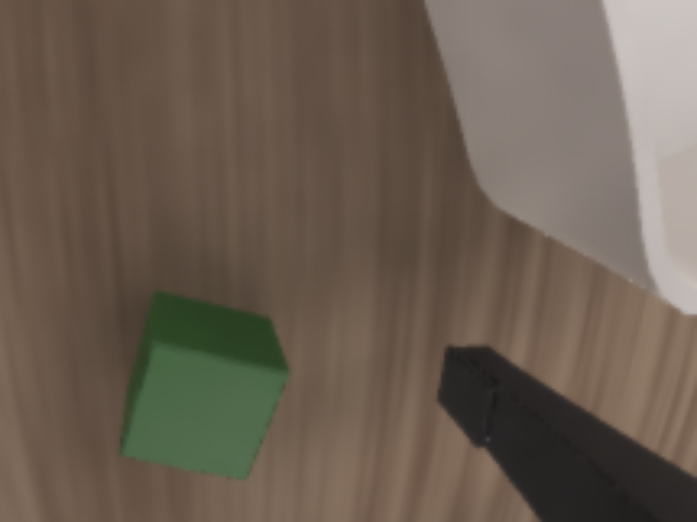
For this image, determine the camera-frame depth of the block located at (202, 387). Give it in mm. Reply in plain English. The camera is separated from the block located at (202, 387) by 89 mm.
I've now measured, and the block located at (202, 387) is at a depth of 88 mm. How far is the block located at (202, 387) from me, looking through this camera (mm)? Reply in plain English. Relative to the camera, the block located at (202, 387) sits at a depth of 88 mm.
